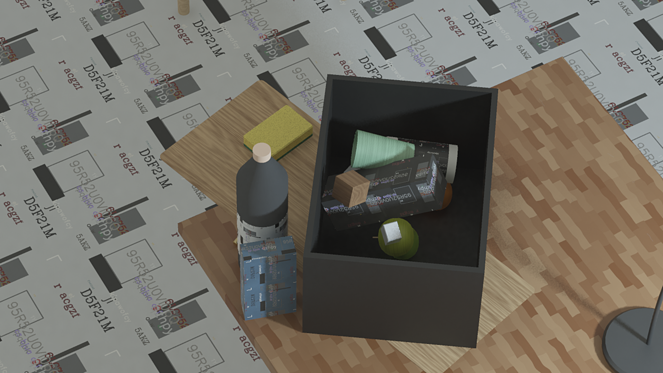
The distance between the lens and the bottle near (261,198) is 4.07 m.
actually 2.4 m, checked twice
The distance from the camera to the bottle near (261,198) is 2.4 m.
